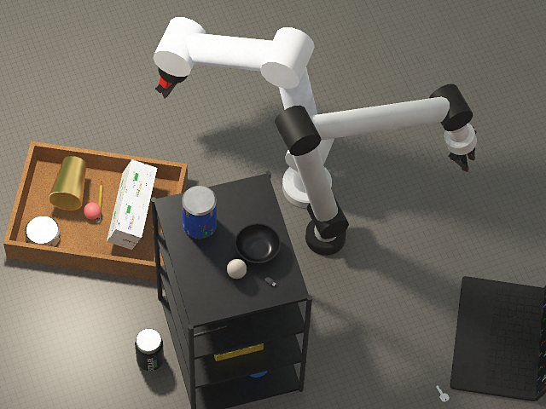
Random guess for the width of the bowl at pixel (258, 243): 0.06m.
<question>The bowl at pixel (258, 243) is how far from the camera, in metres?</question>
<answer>3.73</answer>
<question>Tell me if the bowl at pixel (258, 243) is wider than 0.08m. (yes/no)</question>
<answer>Yes</answer>
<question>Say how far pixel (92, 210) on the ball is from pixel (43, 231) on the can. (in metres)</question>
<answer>0.13</answer>
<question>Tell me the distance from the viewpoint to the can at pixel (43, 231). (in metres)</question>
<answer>4.24</answer>
